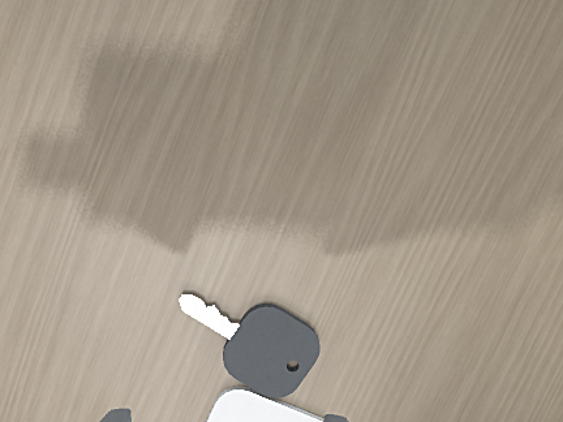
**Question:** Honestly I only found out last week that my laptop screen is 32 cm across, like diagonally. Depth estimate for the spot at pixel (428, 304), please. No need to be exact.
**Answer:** 21 cm

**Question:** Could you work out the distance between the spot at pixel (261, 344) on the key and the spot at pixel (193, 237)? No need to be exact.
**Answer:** 4 cm

